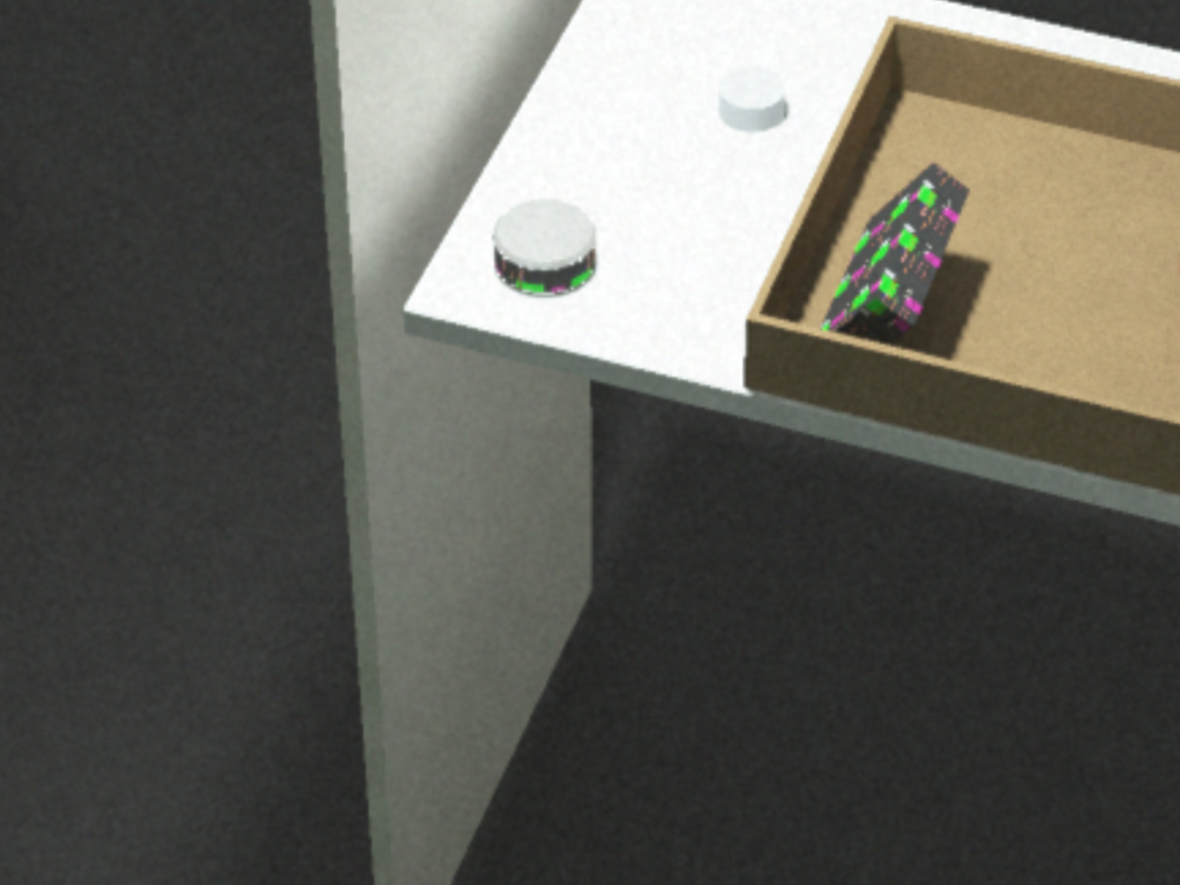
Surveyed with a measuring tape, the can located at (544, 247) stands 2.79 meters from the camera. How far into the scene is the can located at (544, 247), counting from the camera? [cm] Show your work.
Depth = 279.0 cm (given)
There's nothing to calculate: the depth is 279.0 cm.
